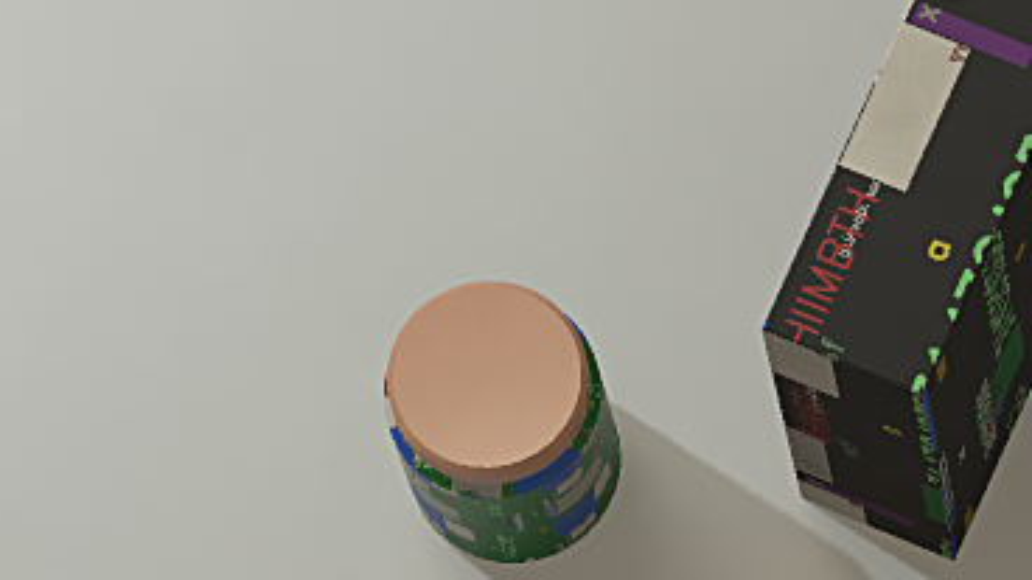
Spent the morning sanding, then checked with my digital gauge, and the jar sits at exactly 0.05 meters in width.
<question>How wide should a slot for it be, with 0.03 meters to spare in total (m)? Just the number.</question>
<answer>0.08</answer>
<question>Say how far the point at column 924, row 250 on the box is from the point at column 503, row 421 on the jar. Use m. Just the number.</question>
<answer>0.12</answer>
